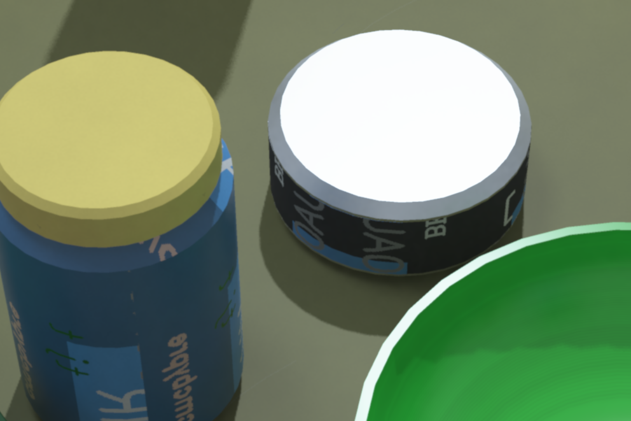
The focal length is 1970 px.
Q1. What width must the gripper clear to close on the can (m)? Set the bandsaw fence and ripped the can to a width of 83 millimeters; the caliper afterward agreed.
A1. 0.083

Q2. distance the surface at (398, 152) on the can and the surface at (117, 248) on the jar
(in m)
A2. 0.132

